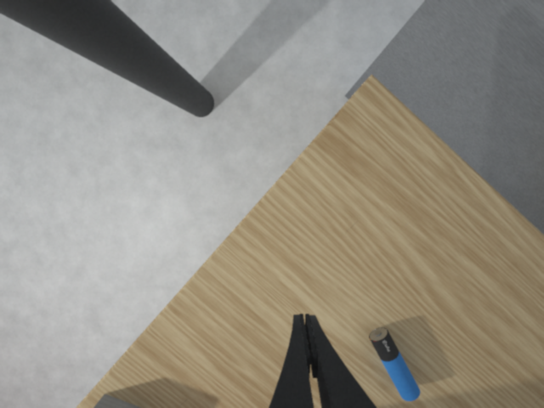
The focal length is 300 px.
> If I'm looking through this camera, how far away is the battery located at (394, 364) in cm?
26.2 centimetres
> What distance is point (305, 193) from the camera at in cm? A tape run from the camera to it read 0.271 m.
27.1 centimetres
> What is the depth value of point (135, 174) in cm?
103.5 centimetres
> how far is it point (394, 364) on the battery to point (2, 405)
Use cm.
163.3 centimetres
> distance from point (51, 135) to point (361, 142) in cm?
115.4 centimetres
